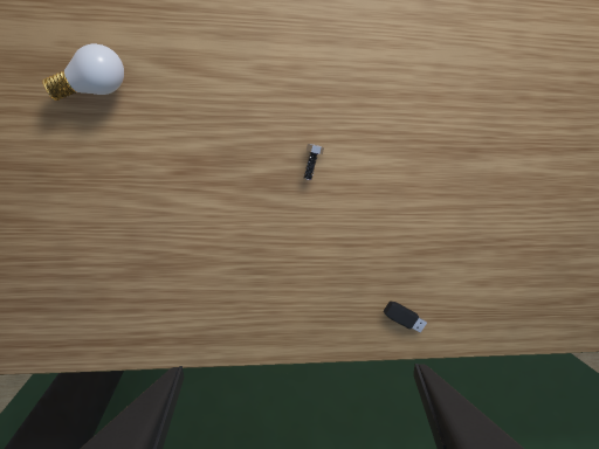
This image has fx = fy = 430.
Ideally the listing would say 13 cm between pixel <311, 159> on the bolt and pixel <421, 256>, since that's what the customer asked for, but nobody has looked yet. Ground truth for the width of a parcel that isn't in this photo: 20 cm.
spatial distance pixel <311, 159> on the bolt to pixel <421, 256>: 14 cm
